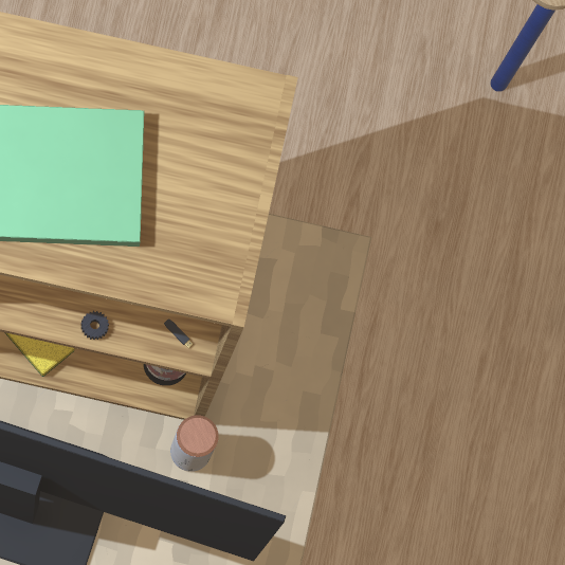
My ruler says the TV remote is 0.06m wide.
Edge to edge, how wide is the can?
~0.05m
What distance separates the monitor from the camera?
~3.32m
